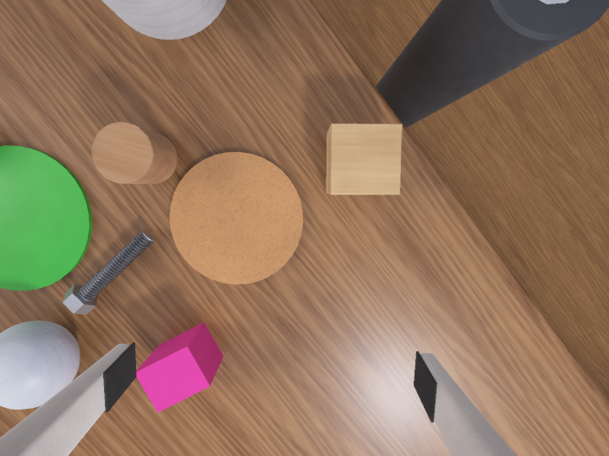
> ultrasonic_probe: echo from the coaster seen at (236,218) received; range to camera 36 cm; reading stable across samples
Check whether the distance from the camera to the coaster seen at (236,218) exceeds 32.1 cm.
yes
